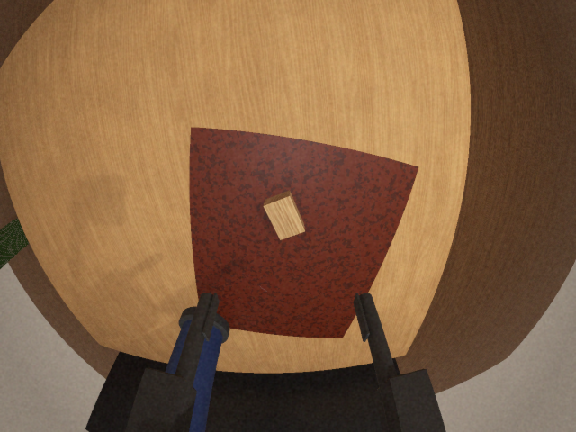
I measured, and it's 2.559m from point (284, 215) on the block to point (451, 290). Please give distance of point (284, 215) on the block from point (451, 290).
2.559m
